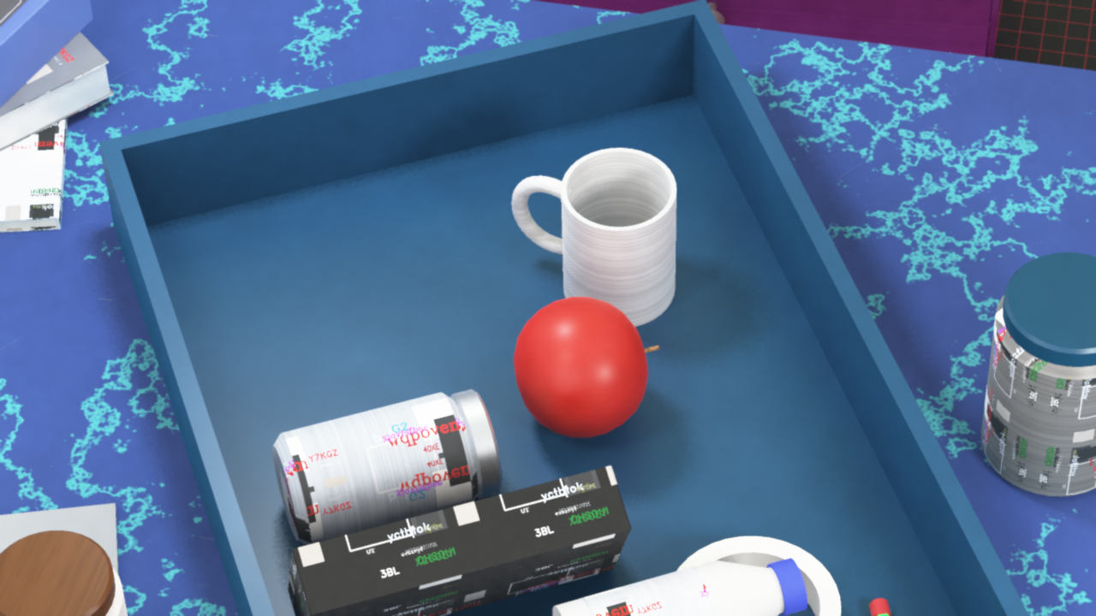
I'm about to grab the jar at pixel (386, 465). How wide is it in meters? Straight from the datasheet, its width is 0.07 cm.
About 0.07m, going by the photo. Is 0.07 cm a typo?
